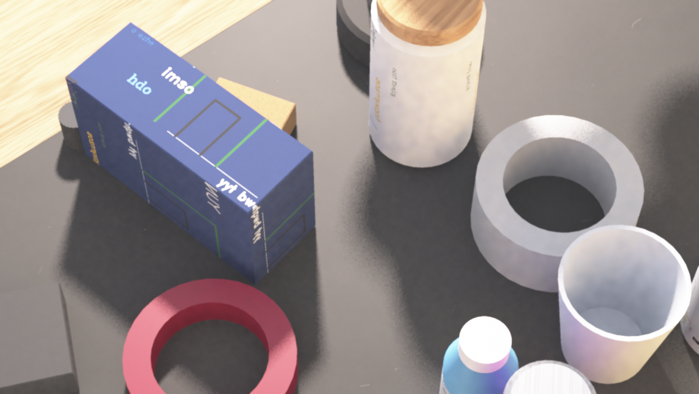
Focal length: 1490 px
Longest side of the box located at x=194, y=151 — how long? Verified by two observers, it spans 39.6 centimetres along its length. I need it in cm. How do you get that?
Actual size: about 39.6 cm (as stated)
So the length is 39.6 cm.
